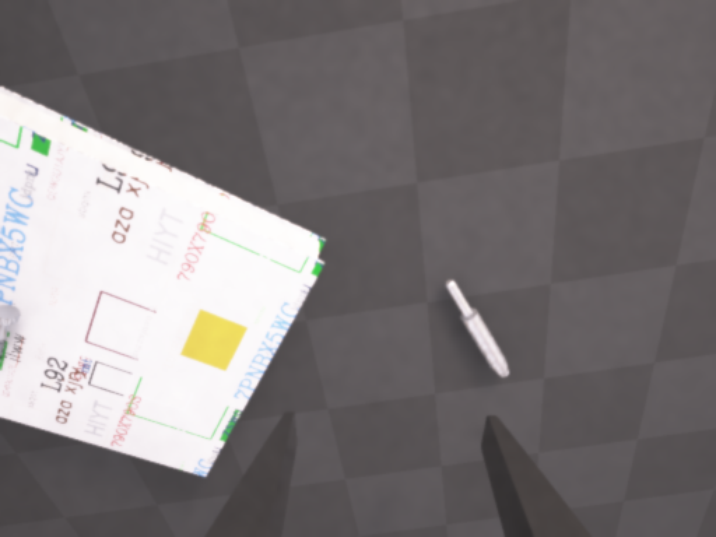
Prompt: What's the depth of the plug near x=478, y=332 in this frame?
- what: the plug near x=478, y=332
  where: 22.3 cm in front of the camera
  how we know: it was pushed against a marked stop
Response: 22.3 cm

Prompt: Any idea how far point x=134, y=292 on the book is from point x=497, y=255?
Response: about 17.1 cm

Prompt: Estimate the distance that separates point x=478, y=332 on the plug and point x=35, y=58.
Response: about 23 cm

